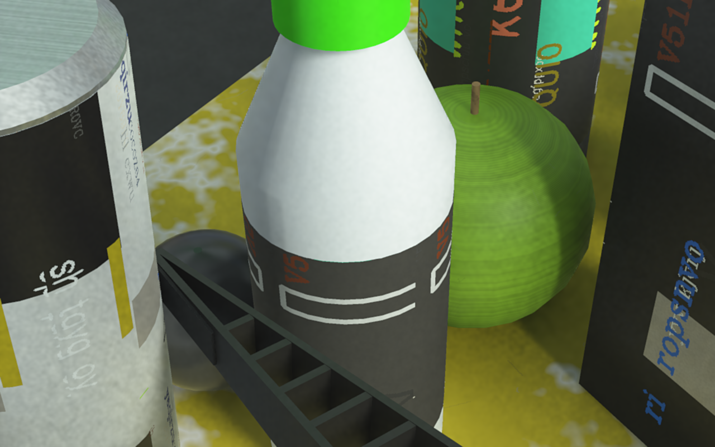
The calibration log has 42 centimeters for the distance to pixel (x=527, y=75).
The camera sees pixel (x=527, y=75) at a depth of 42 centimeters.
